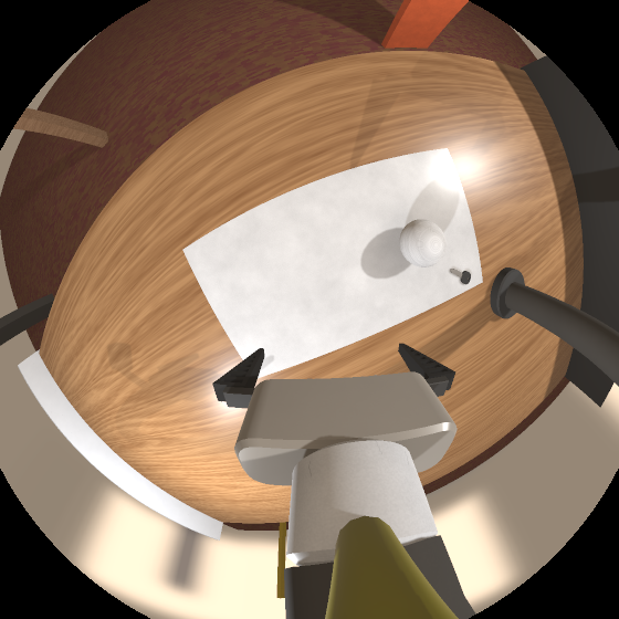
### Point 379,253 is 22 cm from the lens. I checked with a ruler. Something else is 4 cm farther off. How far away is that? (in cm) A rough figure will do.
26 cm

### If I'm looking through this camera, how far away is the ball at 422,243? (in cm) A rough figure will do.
17 cm

